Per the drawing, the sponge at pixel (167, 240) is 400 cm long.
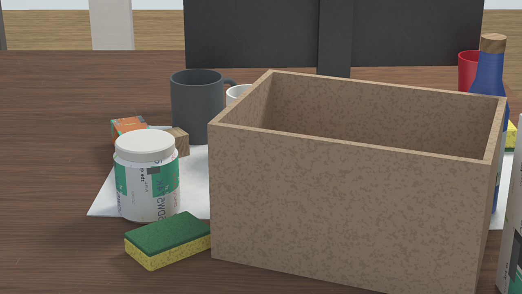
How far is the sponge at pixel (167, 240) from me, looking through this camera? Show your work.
400 cm can't be right, so I'll go by the picture.
Real size ≈ 9.9 cm
Edges: (129, 255), (209, 226)
Apparent size = √((209 - 129)² + (255 - 226)²) = 85 px
Focal length ≈ 790 px
Distance from the camera = focal length · real size / apparent size = 790 · 9.9 / 85 = 92.0 cm
